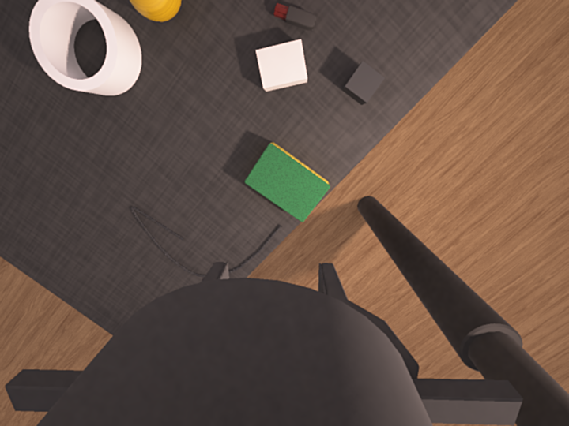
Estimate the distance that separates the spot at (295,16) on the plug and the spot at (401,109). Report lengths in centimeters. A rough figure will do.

17 cm

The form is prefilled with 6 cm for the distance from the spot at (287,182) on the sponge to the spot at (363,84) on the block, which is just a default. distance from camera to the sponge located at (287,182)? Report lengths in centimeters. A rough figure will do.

35 cm

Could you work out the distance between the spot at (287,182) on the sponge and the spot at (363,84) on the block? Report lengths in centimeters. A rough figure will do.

14 cm

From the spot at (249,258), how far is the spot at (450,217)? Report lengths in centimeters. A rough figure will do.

110 cm

